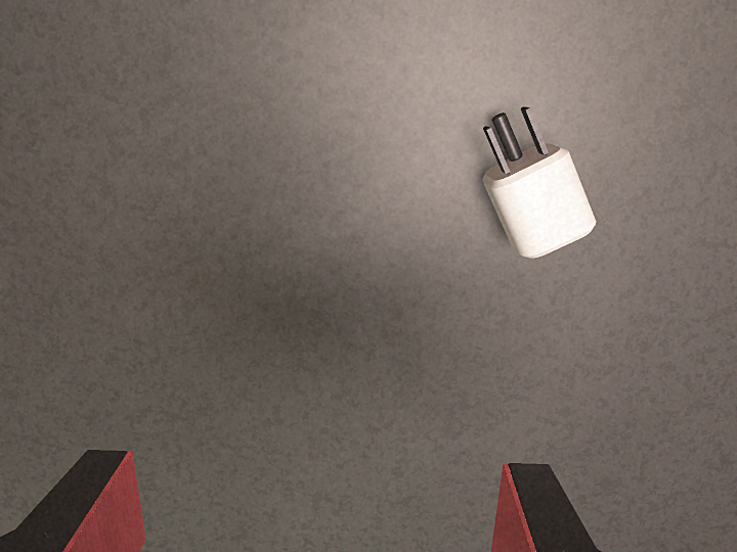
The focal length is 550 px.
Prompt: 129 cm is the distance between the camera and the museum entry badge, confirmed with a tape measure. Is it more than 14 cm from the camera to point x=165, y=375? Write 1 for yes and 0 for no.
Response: 1

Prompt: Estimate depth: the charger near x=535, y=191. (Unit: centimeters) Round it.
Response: 17 cm

